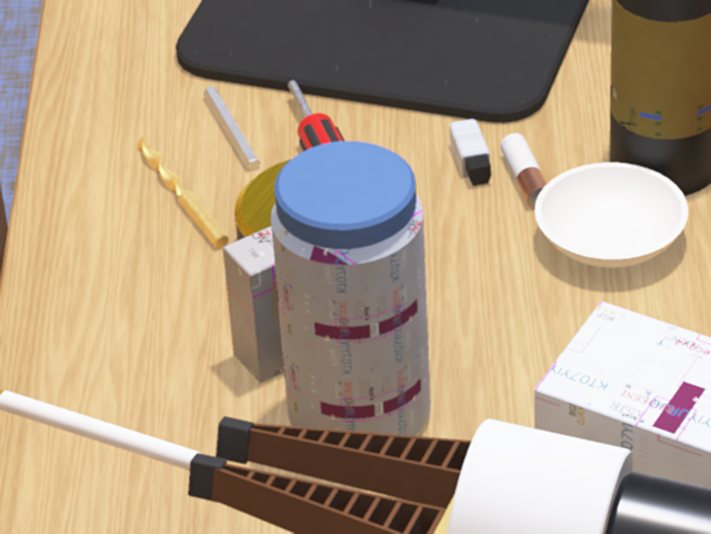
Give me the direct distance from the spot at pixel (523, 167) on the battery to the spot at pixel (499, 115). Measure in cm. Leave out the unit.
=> 5.8
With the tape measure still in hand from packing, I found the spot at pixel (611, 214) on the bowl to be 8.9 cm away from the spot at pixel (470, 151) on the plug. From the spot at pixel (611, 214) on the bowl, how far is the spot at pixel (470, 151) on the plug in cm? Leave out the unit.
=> 8.9
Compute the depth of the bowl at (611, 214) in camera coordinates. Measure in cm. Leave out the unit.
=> 149.7
